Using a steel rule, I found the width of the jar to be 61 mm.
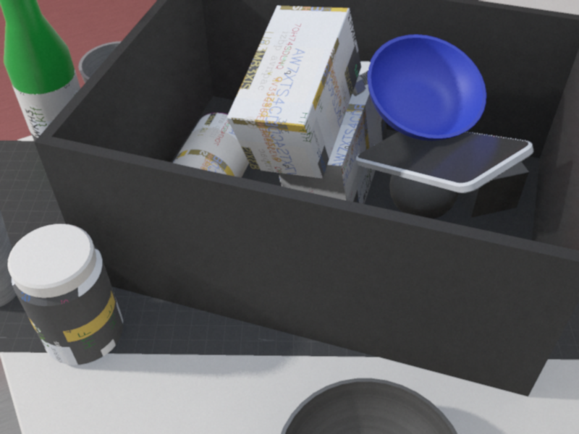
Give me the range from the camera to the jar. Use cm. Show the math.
Real span ≈ 6.1 cm (your figure)
Edge pixels: (27, 314), (106, 274)
Span in the image = √((106 - 27)² + (314 - 274)²) = 89 px
Focal length ≈ 670 px
Depth = focal length · real span / span in the image = 670 · 6.1 / 89 = 45.9 cm
